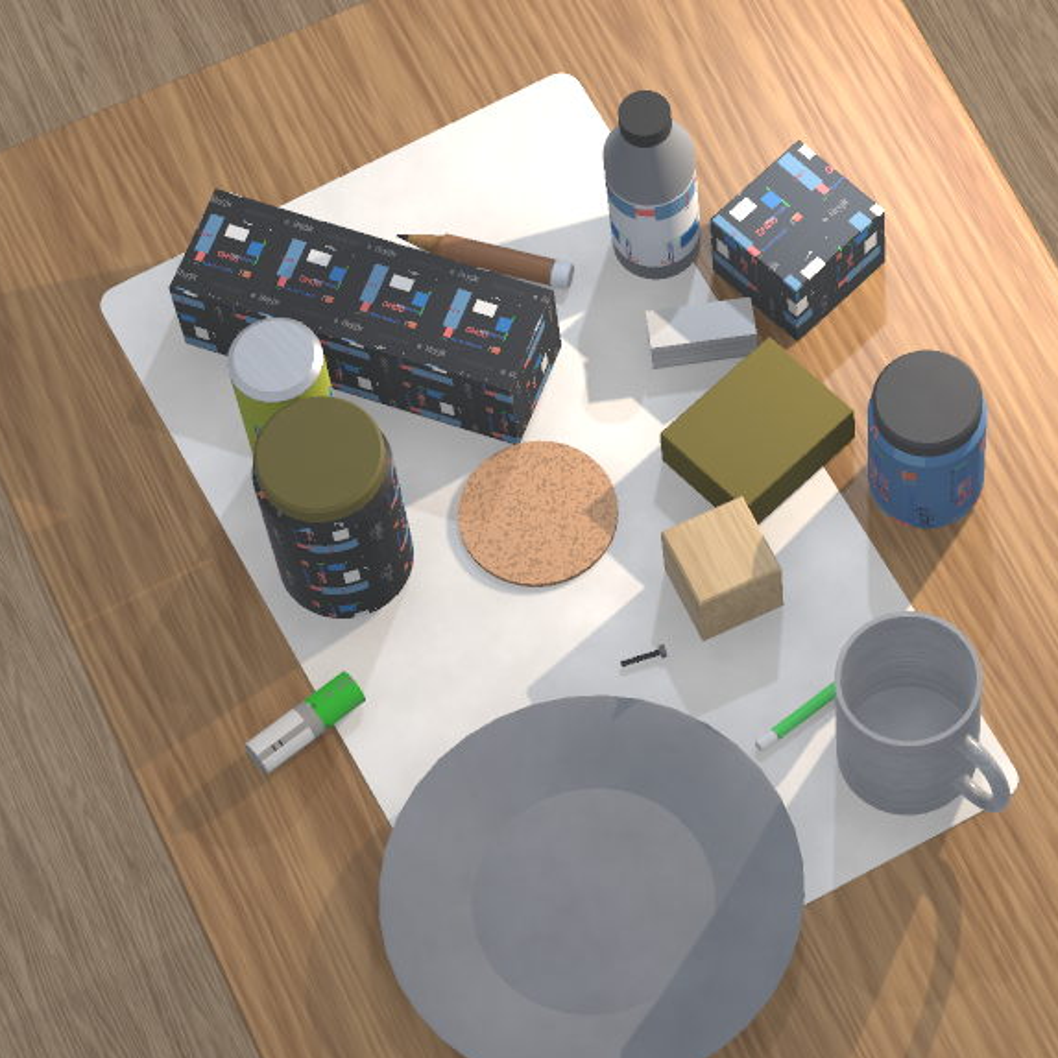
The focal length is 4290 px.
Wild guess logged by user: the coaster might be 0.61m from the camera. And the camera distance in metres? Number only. 2.47
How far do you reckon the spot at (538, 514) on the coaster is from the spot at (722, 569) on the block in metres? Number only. 0.13
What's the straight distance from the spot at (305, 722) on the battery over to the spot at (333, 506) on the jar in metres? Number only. 0.14
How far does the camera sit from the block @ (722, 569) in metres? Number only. 2.4
